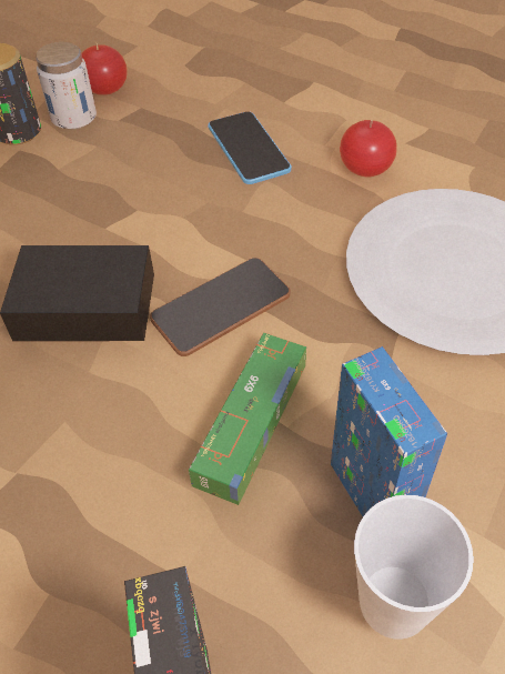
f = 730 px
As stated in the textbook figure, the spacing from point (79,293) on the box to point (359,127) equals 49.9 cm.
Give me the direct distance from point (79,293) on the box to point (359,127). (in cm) 49.9
